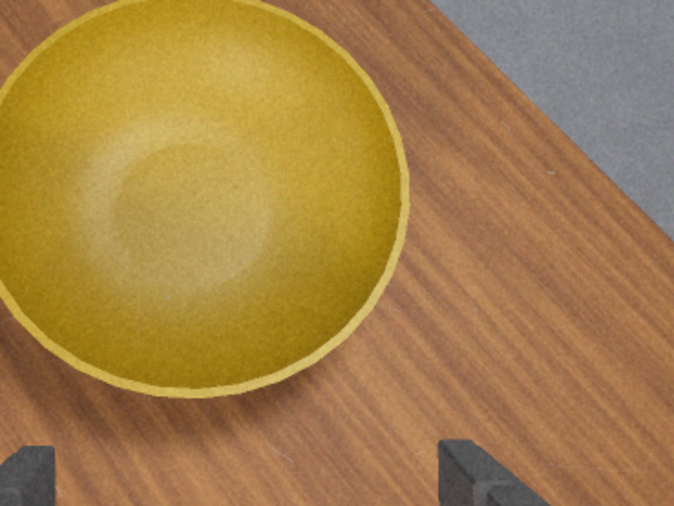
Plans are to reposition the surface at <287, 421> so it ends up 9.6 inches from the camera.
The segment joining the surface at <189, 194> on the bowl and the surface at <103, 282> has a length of 2 inches.
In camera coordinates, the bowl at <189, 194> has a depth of 12.6 inches.
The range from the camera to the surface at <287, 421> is 12.1 inches.
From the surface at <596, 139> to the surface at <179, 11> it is 38.7 inches.
